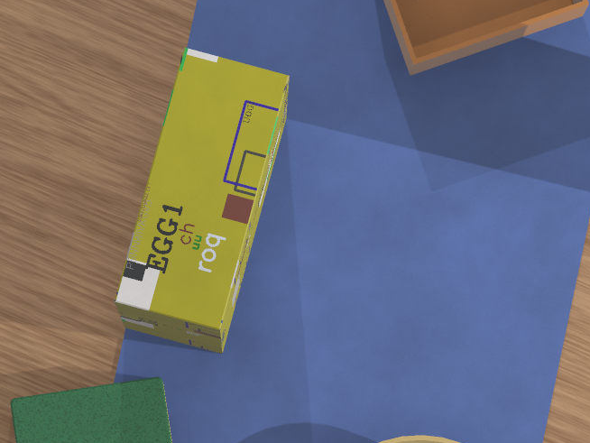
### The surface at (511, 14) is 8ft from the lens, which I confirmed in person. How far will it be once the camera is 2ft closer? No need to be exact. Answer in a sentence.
Going by the figure you gave, it's 6ft.

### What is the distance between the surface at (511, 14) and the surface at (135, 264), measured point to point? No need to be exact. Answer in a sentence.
It comes to 1ft.

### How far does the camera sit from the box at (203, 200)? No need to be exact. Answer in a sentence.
The camera is 7ft from the box at (203, 200).

